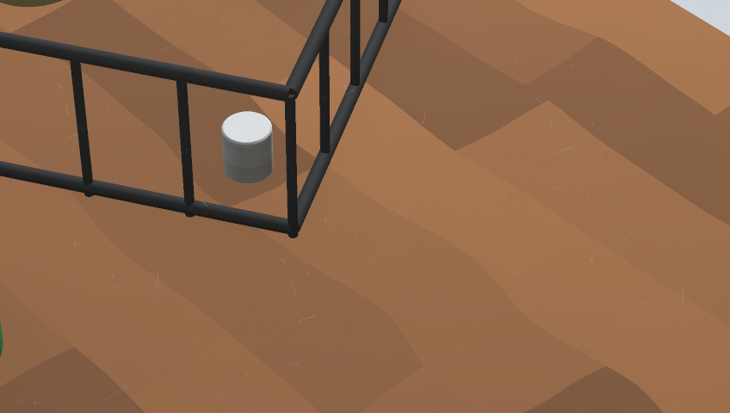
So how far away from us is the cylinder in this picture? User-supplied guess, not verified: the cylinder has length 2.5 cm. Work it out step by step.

Physical size ≈ 3.3 cm
Endpoints: (245, 112), (249, 182)
Apparent size = √((249 − 245)² + (182 − 112)²) = 70 px
Focal length ≈ 2240 px
Depth = focal length × physical size / apparent size = 2240 × 3.3 / 70 = 105.6 cm
